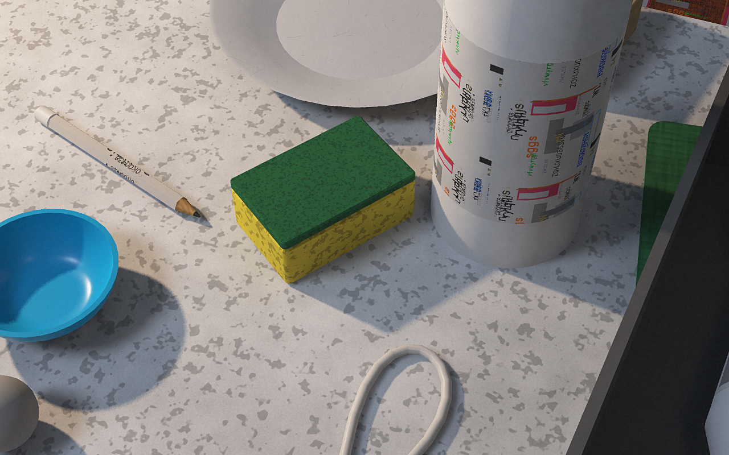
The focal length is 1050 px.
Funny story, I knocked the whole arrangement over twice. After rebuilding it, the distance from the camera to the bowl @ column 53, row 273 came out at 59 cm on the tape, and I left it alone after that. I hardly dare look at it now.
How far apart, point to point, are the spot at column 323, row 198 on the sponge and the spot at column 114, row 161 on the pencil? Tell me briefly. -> 14.3 cm
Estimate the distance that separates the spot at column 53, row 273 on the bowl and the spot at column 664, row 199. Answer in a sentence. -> It comes to 35.7 cm.
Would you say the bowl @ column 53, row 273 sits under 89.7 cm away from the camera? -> Yep.
